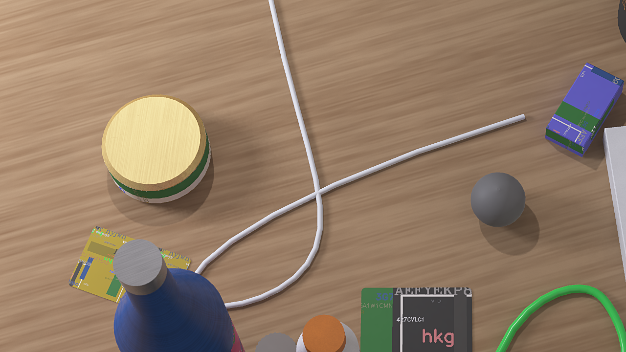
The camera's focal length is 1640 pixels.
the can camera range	130.9 centimetres
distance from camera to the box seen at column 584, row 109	130.3 centimetres
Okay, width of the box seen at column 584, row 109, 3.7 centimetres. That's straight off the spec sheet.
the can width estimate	8.5 centimetres
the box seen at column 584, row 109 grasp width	3.7 centimetres
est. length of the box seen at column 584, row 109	7.1 centimetres
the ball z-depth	127.6 centimetres
